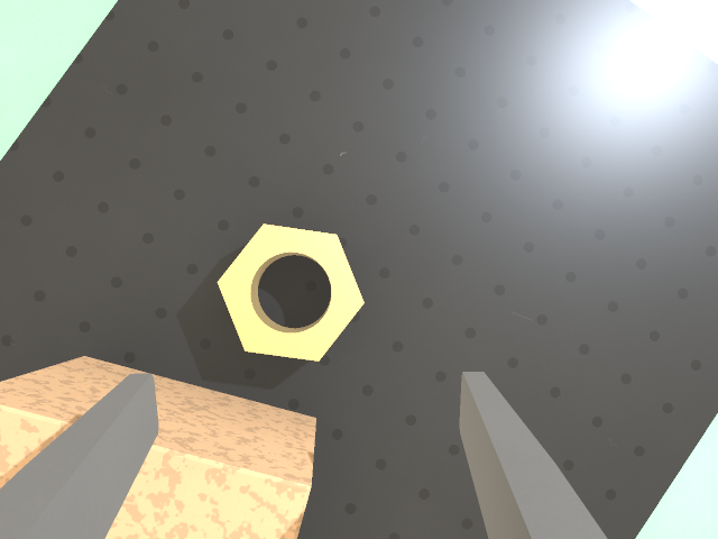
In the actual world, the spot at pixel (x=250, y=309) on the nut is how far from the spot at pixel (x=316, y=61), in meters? 0.087 meters.
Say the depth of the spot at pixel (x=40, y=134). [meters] 0.207 meters.
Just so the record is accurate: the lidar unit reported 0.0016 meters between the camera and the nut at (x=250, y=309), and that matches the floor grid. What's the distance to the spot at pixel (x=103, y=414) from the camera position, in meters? 0.11 meters.
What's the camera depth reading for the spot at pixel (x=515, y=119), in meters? 0.216 meters.
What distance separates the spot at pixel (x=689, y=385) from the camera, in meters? 0.217 meters.
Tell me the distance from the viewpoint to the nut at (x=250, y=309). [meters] I think there's been a mix-up: it looks like 0.189 meters, not 0.0016 meters.
